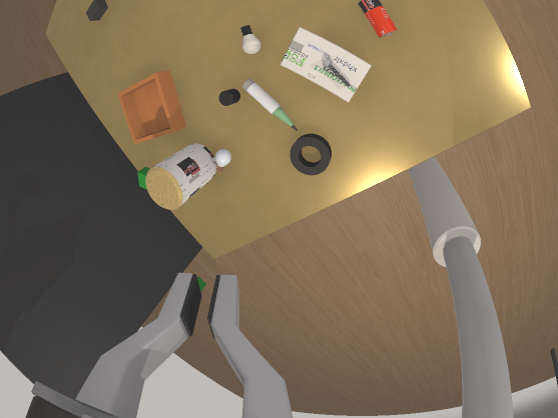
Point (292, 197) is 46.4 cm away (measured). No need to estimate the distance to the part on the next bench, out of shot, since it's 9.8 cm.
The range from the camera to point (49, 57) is 134.4 cm.
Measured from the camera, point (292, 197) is 46.4 cm away.
